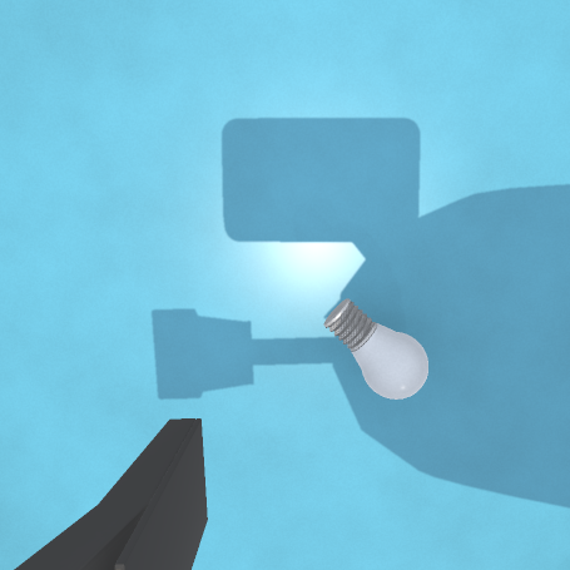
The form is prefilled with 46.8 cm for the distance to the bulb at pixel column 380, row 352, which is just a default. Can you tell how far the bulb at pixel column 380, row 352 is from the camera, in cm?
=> Approximately 15.5 cm
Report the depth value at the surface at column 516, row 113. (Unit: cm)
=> Approximately 15.9 cm
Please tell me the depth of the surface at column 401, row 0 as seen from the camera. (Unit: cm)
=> Approximately 15.6 cm
